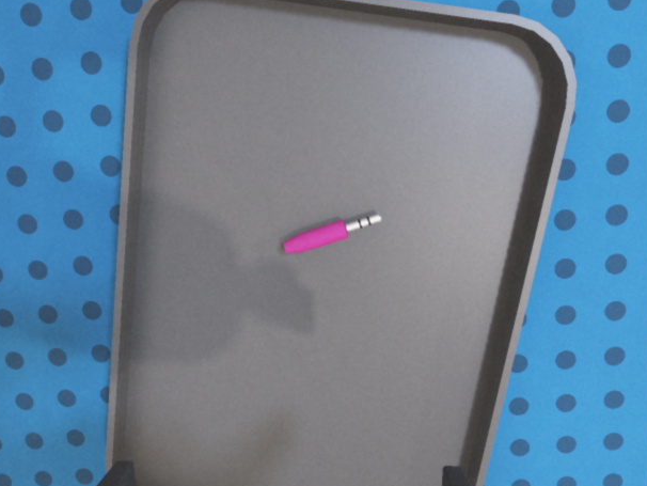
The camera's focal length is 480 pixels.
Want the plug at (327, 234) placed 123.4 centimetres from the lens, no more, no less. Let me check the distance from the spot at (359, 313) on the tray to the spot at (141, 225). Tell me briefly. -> About 9.4 centimetres apart.
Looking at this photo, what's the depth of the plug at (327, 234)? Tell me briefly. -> Maybe 18.1 centimetres.
